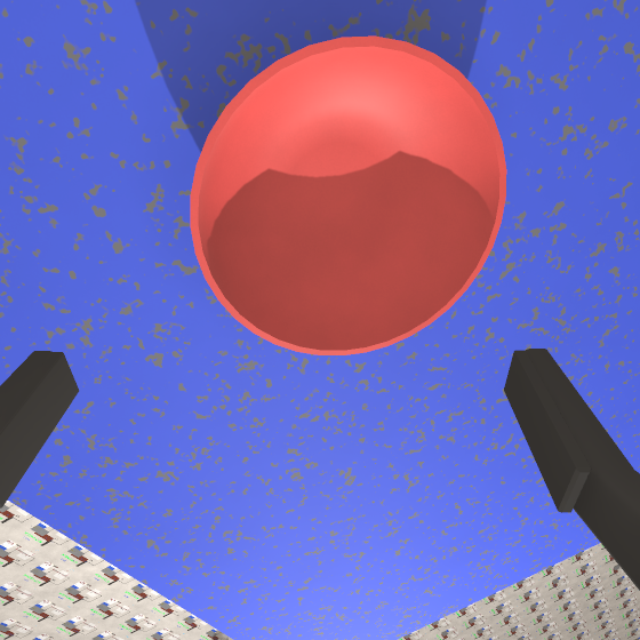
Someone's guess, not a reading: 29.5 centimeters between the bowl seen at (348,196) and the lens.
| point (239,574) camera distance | 35.9 centimeters |
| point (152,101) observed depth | 18.6 centimeters |
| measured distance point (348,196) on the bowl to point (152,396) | 15.1 centimeters |
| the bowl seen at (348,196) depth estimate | 21.7 centimeters |
